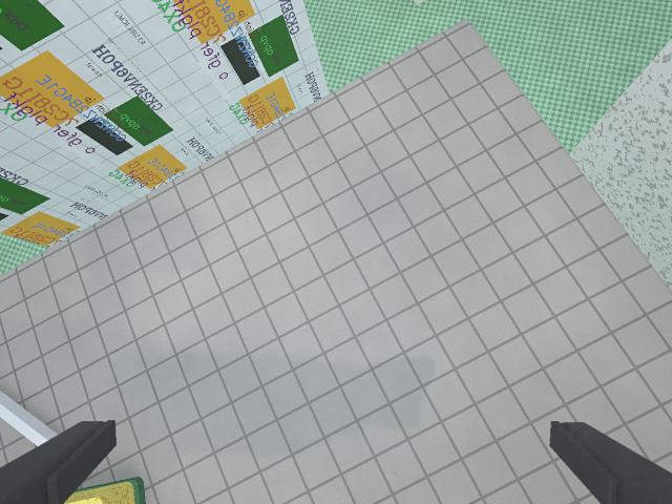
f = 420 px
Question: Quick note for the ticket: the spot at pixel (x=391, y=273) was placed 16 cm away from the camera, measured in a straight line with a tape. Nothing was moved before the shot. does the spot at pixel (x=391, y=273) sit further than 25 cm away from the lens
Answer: no

